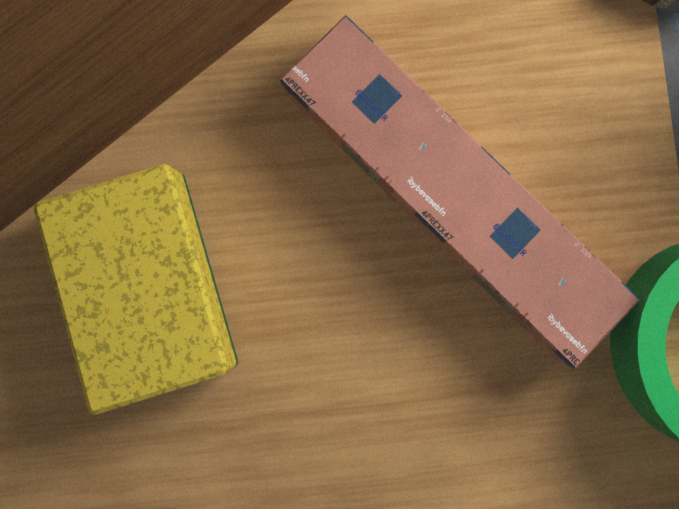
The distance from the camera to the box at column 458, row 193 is 0.445 m.
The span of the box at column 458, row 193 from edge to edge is 0.045 m.
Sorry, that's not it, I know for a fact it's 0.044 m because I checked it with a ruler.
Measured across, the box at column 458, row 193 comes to 0.044 m.
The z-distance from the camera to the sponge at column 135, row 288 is 0.432 m.
